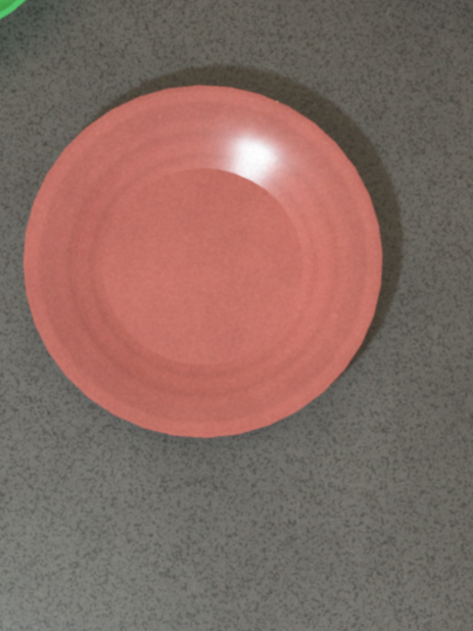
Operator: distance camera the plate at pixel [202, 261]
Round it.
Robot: roughly 44 in
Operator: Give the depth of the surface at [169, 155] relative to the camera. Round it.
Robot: roughly 44 in
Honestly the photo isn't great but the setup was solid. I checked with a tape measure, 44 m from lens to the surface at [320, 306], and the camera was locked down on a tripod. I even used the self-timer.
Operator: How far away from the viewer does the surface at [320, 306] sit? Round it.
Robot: 44 m can't be right. It looks like about 44 in.
